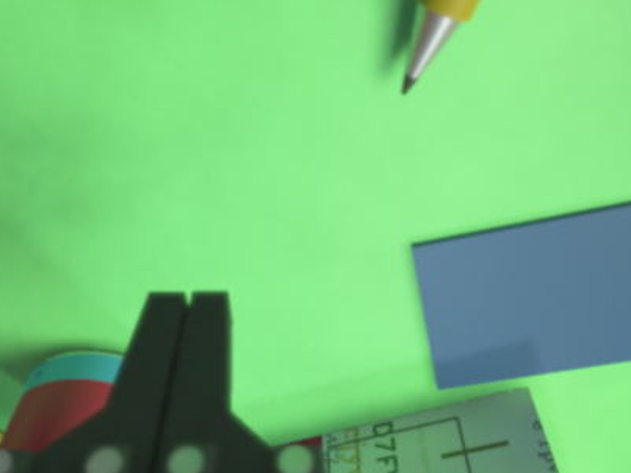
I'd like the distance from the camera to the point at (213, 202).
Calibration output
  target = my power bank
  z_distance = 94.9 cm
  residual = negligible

Approx. 14.4 cm

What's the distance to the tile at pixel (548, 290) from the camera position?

Approx. 16.5 cm

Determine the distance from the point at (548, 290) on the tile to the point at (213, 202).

Approx. 10.4 cm

